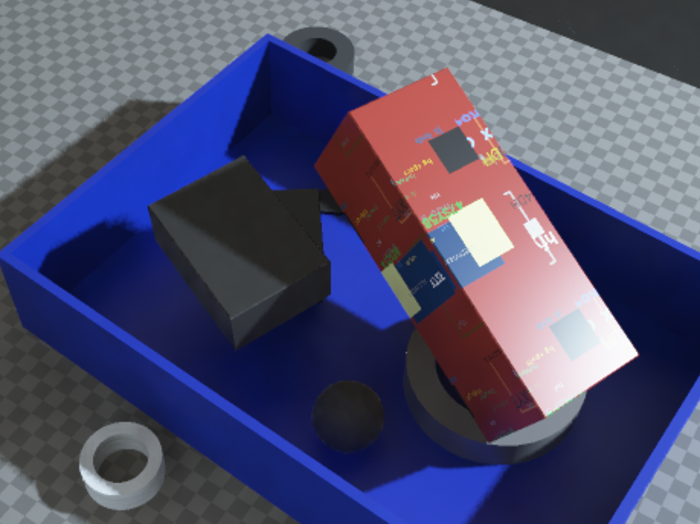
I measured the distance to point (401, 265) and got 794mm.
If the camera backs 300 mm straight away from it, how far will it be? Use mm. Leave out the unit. 1094
